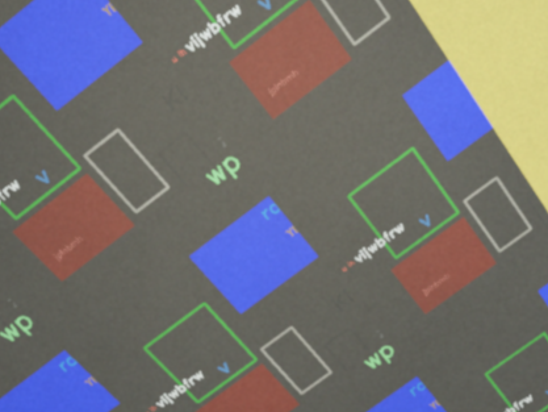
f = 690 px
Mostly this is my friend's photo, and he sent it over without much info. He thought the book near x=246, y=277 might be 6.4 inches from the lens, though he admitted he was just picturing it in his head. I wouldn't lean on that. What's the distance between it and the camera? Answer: 5.8 inches.
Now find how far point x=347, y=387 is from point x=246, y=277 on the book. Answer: 1.4 inches.
